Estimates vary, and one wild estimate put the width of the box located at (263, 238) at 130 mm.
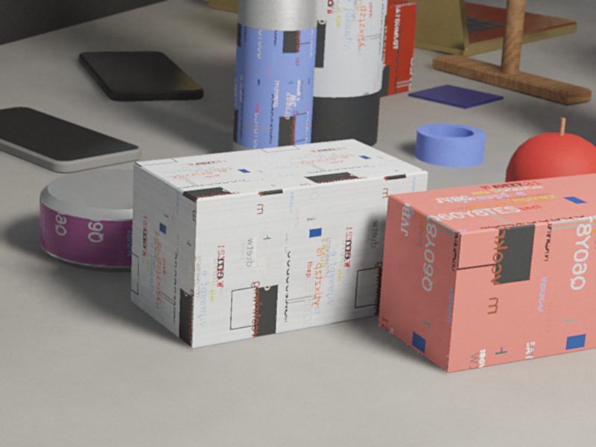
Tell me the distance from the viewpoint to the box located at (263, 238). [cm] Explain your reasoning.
True span ≈ 12.5 cm
Opposite edges: (132, 258), (385, 232)
Span in the image = sqrt((385 - 132)^2 + (258 - 232)^2) = 254 px
Focal length ≈ 1470 px
Depth = focal length * true span / span in the image = 1470 * 12.5 / 254 = 72.3 cm
